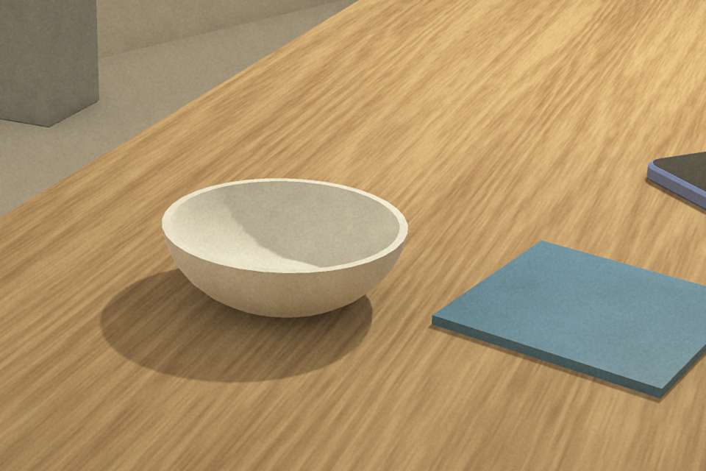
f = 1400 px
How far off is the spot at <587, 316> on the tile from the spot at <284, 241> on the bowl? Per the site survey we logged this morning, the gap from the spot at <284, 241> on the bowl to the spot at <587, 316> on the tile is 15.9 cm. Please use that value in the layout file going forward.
15.9 cm.

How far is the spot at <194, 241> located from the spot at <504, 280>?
~15.4 cm.

